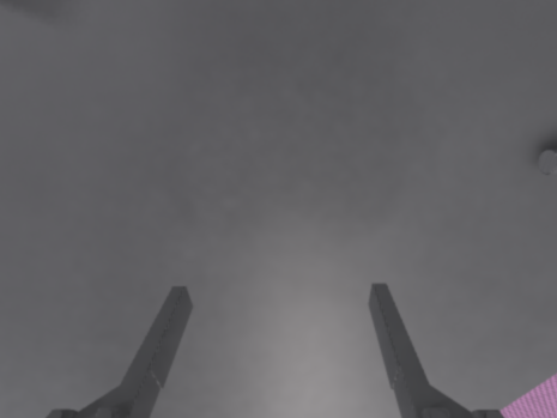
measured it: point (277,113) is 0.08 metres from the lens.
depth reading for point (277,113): 0.08 metres.
